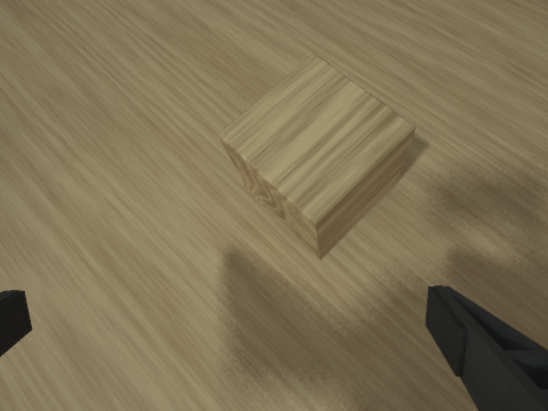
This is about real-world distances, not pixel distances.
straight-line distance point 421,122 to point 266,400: 157 millimeters
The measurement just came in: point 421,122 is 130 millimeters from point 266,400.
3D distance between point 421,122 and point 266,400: 130 millimeters
